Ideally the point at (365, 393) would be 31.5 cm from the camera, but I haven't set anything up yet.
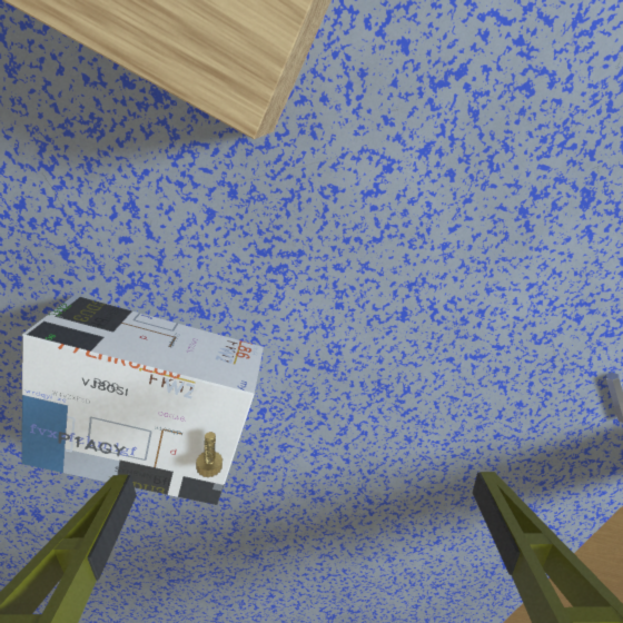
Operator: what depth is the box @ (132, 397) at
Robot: around 20.7 cm
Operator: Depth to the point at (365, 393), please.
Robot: around 26.7 cm
